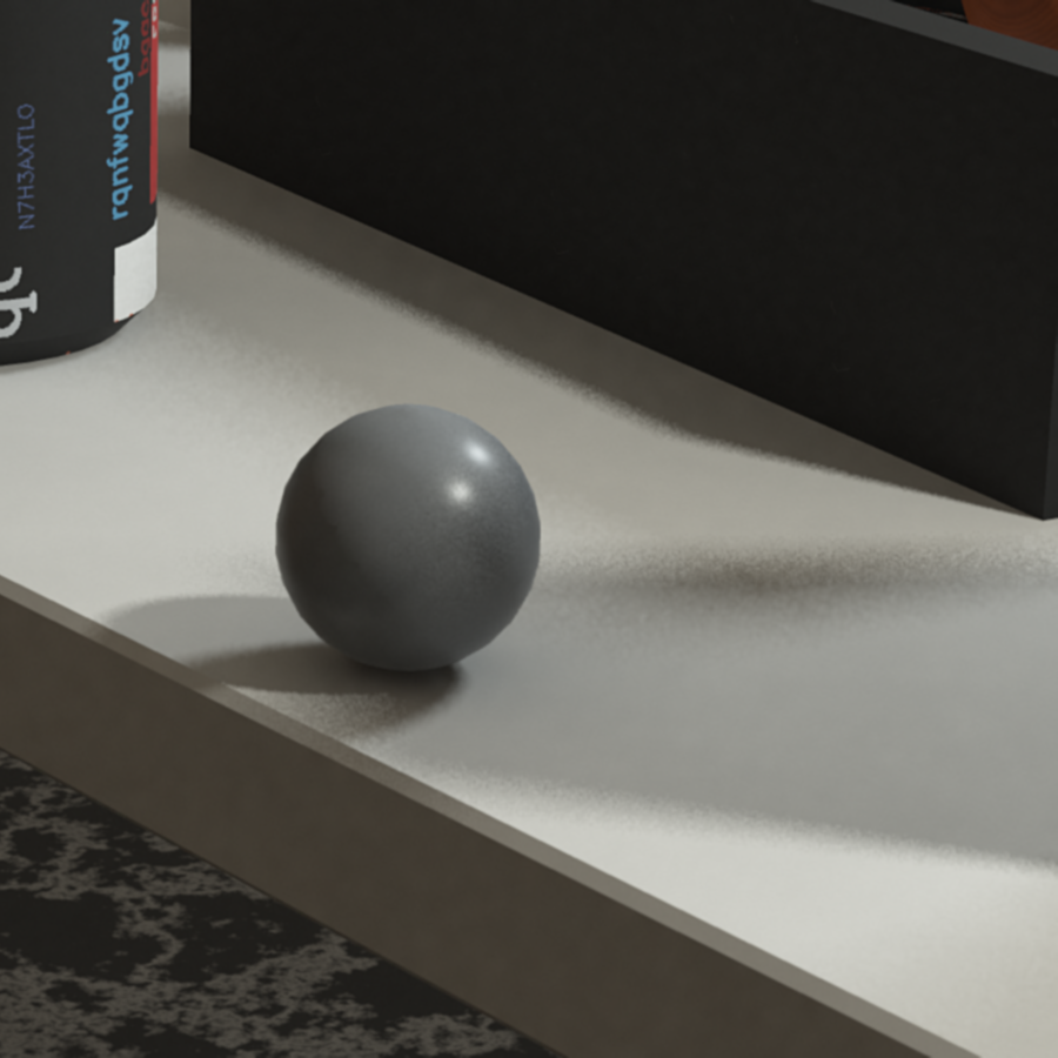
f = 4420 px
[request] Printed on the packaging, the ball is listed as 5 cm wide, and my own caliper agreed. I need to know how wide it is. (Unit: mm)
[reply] 50 mm
